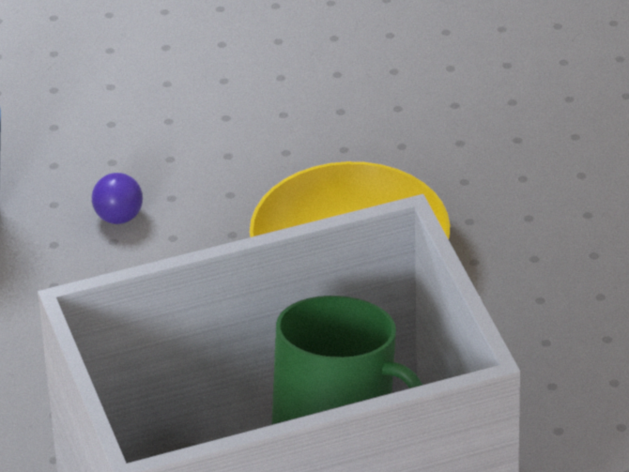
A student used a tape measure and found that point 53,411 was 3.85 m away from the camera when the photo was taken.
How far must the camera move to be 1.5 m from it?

2.35 m

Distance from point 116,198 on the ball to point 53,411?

about 0.44 m

